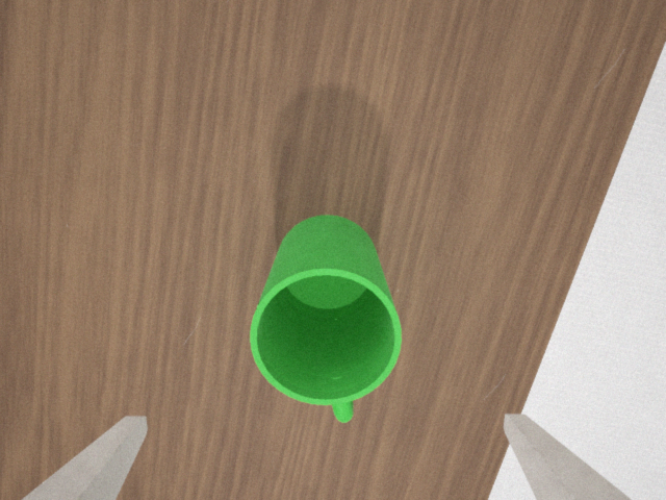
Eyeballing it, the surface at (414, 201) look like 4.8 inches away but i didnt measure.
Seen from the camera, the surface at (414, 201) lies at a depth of 11.9 inches.
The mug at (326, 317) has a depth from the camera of 12 inches.
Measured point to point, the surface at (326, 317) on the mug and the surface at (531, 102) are 7.5 inches apart.
